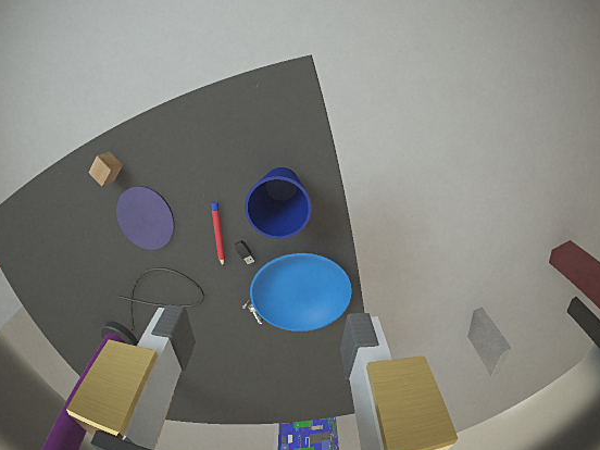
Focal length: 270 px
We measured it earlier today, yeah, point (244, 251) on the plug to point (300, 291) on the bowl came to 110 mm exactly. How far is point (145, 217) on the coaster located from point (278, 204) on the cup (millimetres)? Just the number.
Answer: 203
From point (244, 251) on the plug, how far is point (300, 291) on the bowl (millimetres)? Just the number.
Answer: 110
